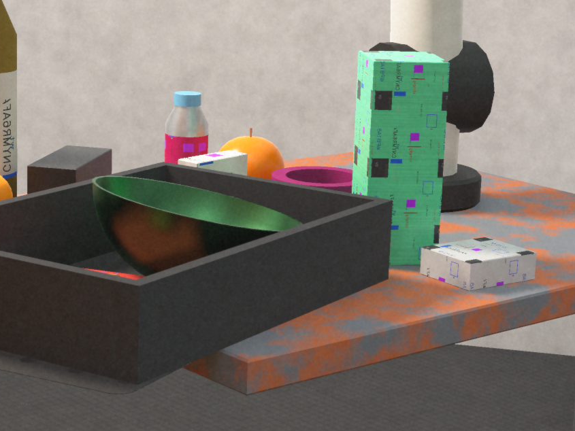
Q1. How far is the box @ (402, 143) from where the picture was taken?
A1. 1.52 m

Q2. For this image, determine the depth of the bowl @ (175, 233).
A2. 1.33 m

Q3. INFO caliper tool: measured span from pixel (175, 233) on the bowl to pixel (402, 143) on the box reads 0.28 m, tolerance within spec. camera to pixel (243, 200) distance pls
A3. 1.48 m

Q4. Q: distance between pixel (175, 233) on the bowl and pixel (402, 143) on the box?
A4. 0.28 m

